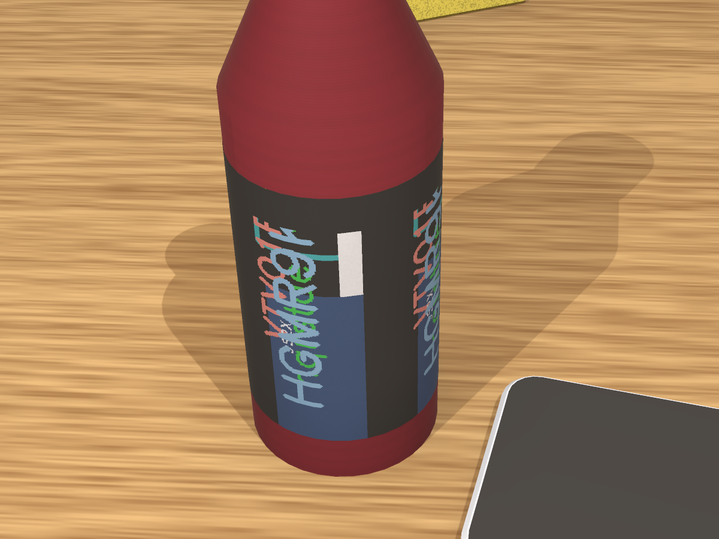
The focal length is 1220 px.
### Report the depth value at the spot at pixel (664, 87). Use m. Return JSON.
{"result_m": 0.517}

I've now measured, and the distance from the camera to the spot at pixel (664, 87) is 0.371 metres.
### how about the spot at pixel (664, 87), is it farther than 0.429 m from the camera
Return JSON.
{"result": false}

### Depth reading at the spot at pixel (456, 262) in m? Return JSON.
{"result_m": 0.307}

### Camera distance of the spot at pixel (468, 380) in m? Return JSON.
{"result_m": 0.273}

